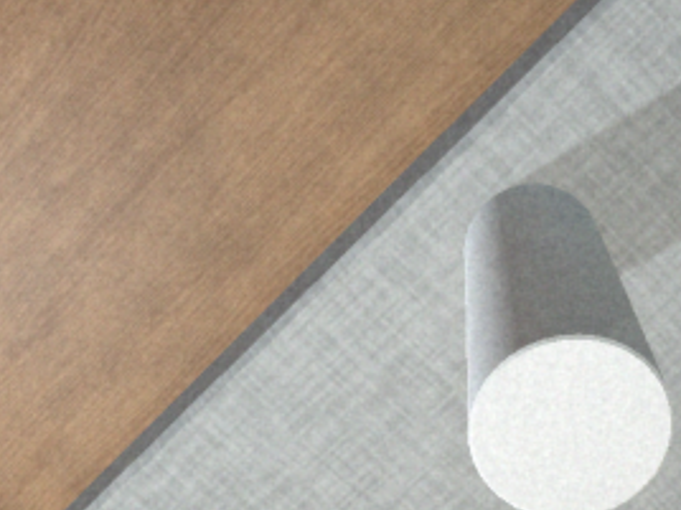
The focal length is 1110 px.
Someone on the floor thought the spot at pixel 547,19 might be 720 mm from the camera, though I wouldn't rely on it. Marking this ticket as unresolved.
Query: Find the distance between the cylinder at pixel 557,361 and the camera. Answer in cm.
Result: 14 cm
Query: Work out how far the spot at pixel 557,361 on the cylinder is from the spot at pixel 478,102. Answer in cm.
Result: 10.4 cm
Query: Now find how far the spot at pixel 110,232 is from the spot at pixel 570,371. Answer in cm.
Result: 80.1 cm
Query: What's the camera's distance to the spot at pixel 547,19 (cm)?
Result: 82.2 cm
